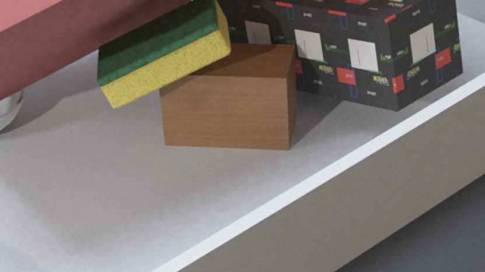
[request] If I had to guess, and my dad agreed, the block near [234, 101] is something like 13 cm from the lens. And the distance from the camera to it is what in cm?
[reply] 104
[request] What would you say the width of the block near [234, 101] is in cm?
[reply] 10
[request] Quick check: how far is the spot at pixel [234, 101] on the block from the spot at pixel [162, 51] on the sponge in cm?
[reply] 7
